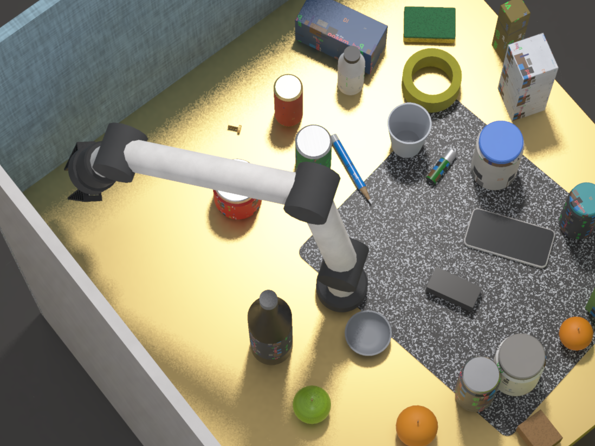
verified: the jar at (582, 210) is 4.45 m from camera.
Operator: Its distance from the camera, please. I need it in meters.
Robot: 4.45 m
